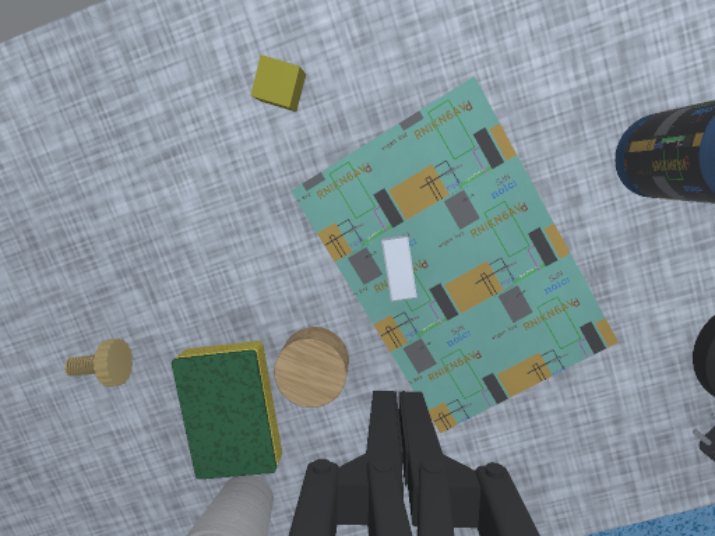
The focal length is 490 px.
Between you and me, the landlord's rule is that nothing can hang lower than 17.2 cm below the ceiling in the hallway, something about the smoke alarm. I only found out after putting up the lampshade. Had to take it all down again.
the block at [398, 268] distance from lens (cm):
35.1
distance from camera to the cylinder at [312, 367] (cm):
38.3
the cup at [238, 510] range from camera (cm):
38.6
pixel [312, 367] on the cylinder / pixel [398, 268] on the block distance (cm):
10.6
